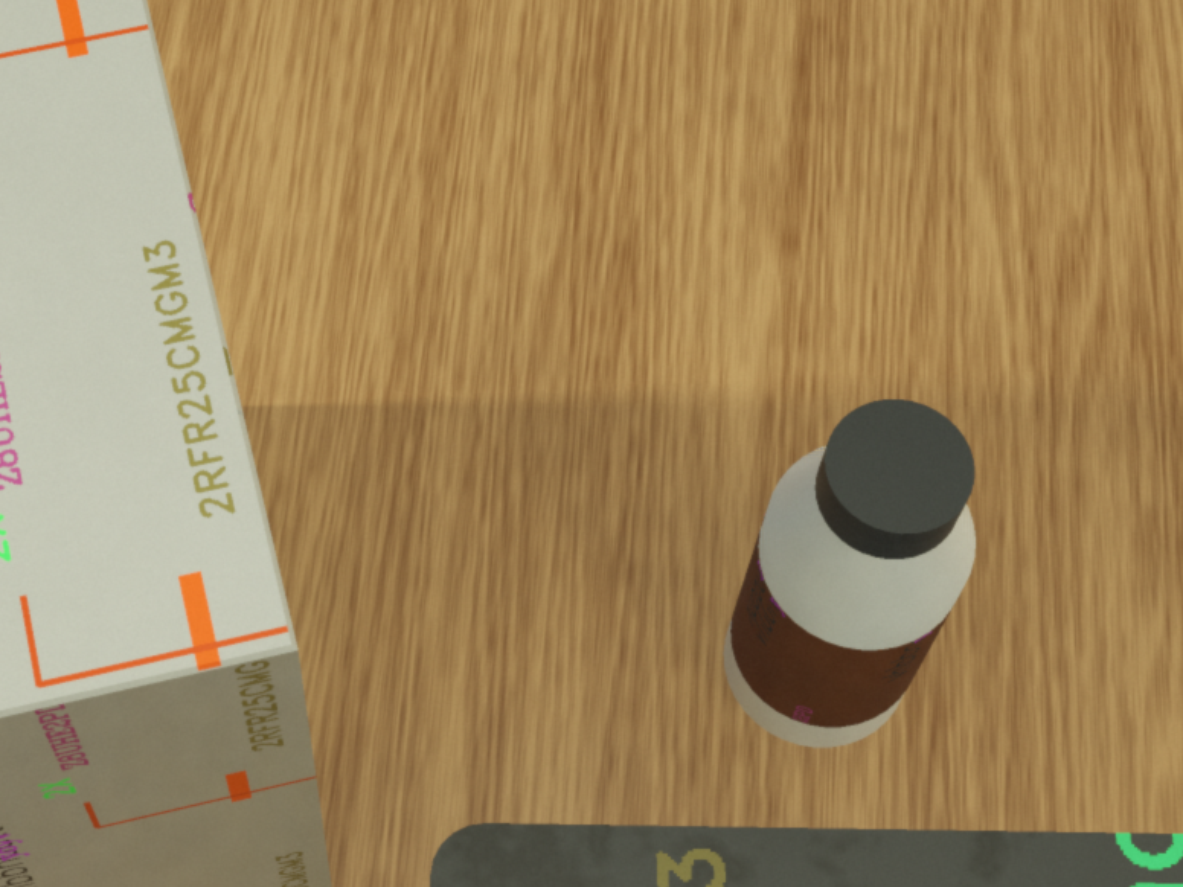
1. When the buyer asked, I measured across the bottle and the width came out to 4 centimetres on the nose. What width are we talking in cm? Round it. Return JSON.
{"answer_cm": 4}
